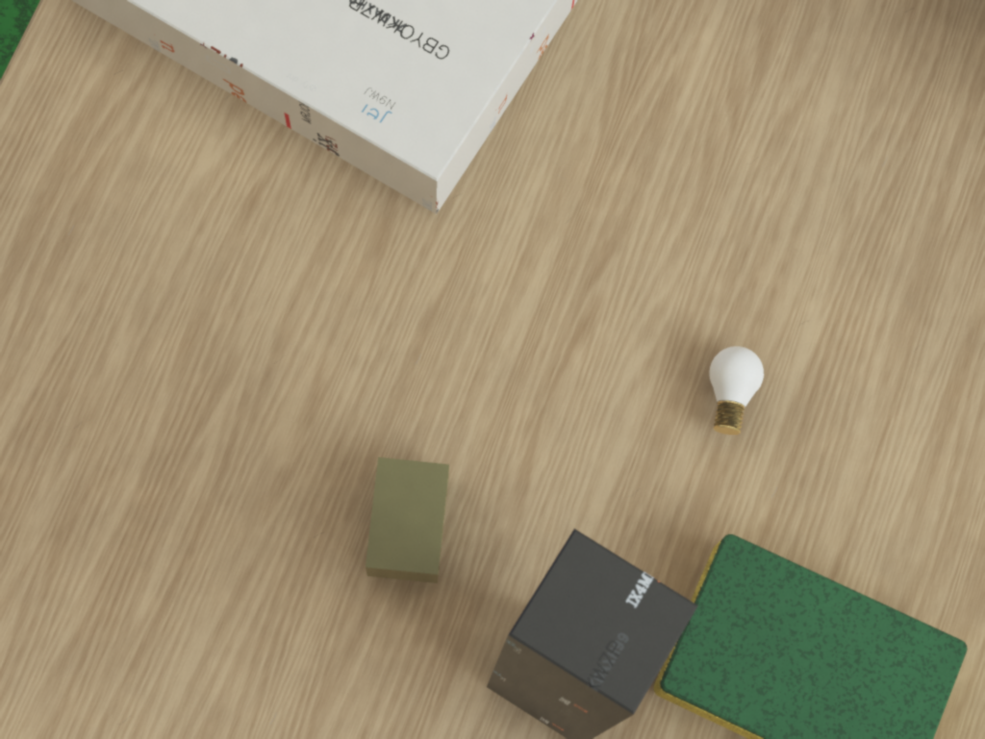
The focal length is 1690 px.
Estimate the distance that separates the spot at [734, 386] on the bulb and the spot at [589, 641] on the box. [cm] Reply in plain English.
Going straight from the spot at [734, 386] on the bulb to the spot at [589, 641] on the box covers 22.4 cm.
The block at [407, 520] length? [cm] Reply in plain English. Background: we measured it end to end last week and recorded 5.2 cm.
The span of the block at [407, 520] along its longest direction is 5.2 cm.
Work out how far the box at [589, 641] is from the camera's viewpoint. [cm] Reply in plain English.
The distance between the lens and the box at [589, 641] is 55.8 cm.
